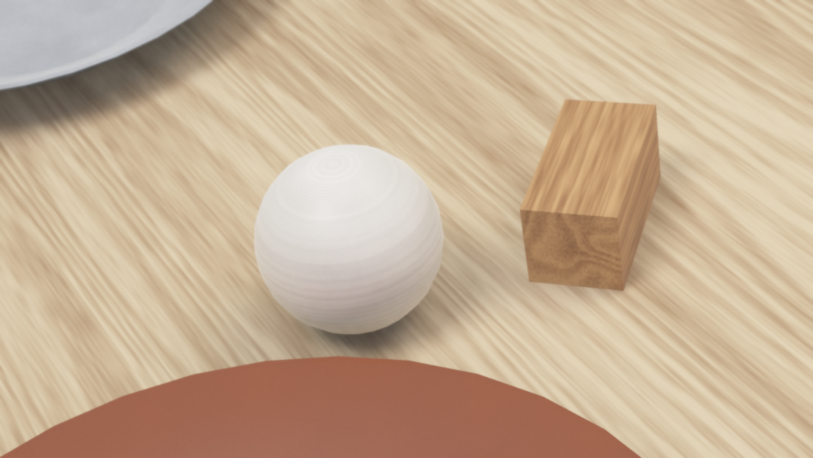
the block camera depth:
49.8 cm
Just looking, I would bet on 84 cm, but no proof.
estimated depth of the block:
49.8 cm
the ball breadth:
5.4 cm
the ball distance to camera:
47.1 cm
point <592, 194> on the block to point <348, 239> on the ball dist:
7.7 cm
